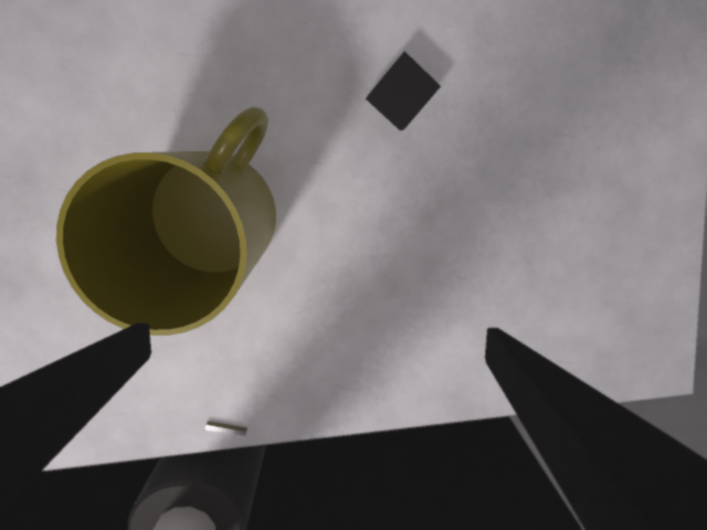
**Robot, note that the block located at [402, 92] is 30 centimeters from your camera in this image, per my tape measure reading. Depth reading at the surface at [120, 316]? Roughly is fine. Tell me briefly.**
Depth: 23 centimeters.

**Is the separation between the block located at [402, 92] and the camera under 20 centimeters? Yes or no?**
No.

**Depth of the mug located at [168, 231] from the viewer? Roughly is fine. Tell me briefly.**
33 centimeters.

